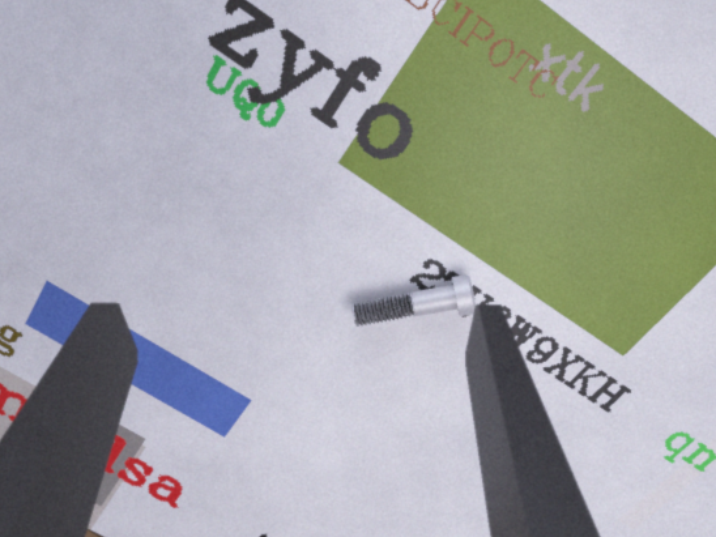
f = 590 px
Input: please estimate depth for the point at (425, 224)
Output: 22.7 cm
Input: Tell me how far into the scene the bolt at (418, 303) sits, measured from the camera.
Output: 22.6 cm
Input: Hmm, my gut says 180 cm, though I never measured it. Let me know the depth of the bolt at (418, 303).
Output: 22.6 cm
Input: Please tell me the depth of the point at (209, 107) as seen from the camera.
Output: 21.5 cm
